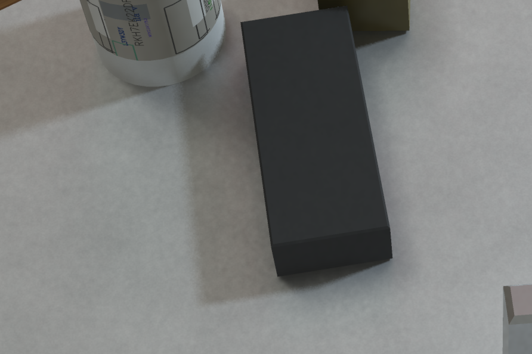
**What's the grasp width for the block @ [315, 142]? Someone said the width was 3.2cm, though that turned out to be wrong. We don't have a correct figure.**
Looks like 3.9cm.

